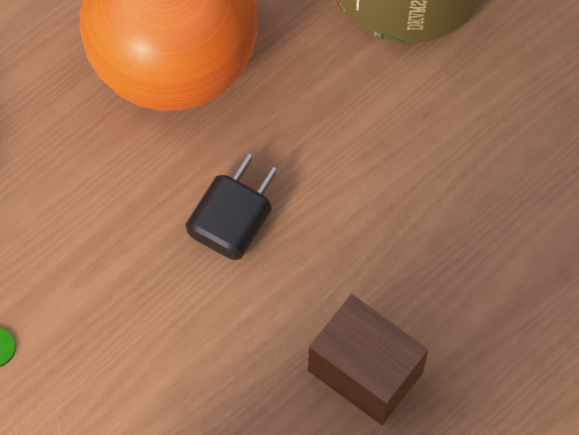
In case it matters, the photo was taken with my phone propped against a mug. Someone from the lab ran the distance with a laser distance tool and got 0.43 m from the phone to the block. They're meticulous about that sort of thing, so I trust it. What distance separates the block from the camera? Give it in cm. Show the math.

Distance = 43.0 cm (given)
So the depth is 43.0 cm.
